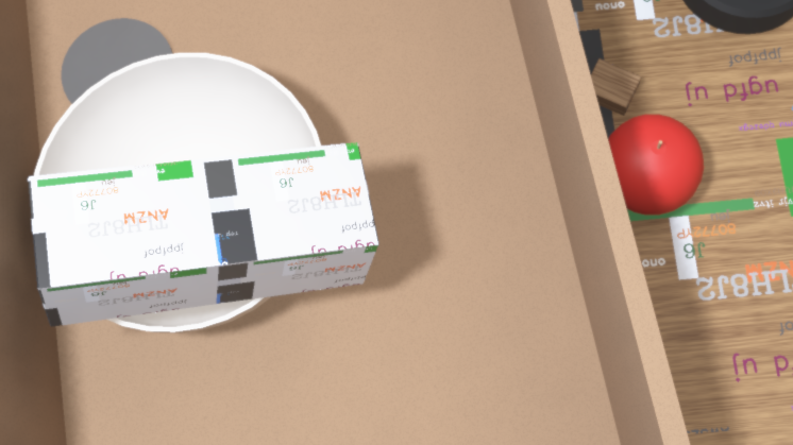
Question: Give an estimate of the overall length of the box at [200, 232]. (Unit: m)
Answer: 0.193

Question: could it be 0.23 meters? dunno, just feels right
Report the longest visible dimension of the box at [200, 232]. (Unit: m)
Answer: 0.193

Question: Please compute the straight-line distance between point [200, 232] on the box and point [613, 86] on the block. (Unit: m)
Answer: 0.341

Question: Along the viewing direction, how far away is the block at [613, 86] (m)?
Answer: 0.86

